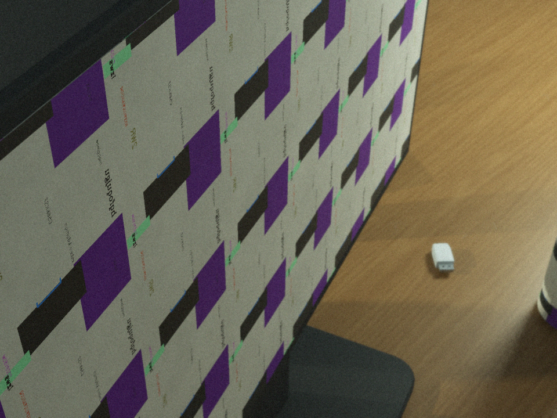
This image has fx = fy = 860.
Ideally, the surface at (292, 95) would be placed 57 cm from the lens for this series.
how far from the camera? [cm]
48.7 cm
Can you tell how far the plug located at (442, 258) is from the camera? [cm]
84.9 cm
